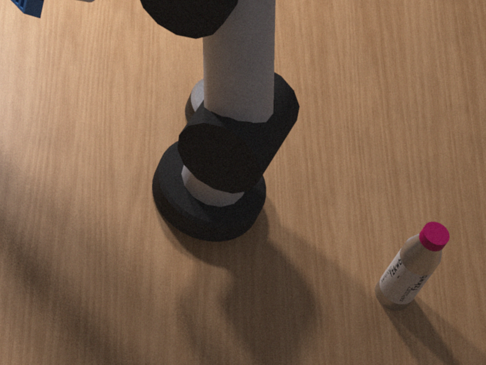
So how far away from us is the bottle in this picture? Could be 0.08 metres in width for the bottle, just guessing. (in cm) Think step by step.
Real size ≈ 4.3 cm
Endpoints: (397, 254), (429, 277)
Apparent size = √((429 - 397)² + (277 - 254)²) = 39 px
Focal length ≈ 1570 px
Distance from the camera = focal length · real size / apparent size = 1570 · 4.3 / 39 = 173.1 cm
